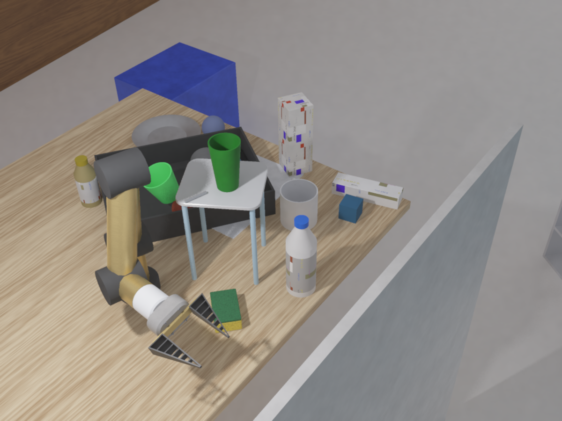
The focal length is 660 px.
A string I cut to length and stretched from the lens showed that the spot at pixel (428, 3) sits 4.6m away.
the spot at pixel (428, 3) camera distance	4.6m
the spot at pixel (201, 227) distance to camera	1.6m
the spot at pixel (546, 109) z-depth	3.5m
